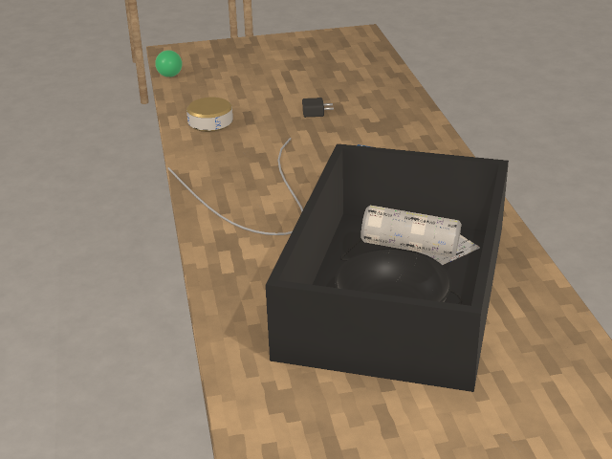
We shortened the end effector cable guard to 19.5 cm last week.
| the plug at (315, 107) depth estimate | 183 cm |
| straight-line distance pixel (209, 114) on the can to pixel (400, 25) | 230.9 cm |
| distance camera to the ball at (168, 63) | 198.4 cm |
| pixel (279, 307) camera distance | 119.3 cm |
